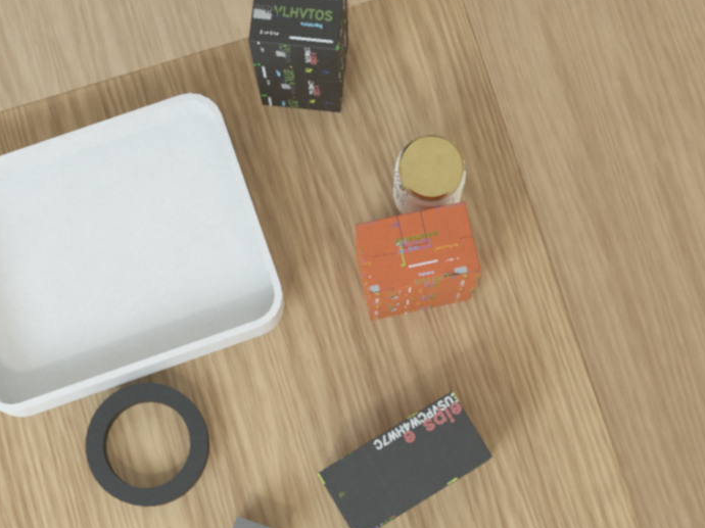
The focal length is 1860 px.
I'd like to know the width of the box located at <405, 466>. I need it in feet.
Approximately 0.2 feet.
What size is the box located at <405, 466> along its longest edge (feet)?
Approximately 0.4 feet.
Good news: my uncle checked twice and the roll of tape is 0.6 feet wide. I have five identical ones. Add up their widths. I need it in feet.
3 feet.
